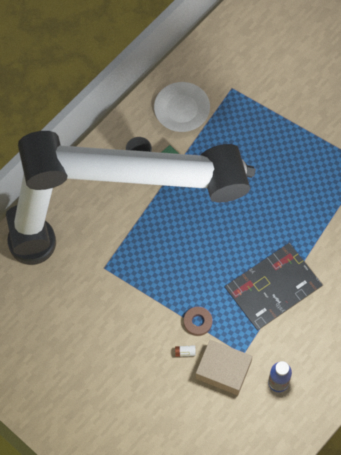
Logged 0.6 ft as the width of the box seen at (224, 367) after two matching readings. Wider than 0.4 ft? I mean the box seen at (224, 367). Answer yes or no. Yes
